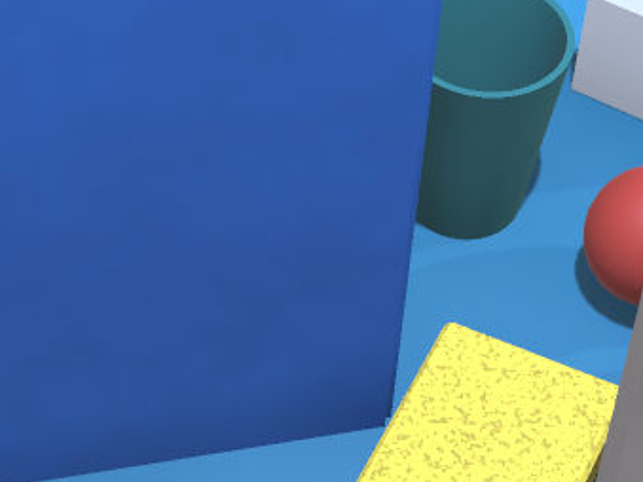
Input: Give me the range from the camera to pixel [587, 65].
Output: 100.8 centimetres
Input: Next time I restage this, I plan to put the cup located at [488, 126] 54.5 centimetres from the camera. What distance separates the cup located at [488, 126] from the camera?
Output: 90 centimetres
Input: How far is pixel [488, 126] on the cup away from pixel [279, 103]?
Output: 17.1 centimetres
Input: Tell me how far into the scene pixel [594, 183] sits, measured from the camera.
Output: 98.7 centimetres
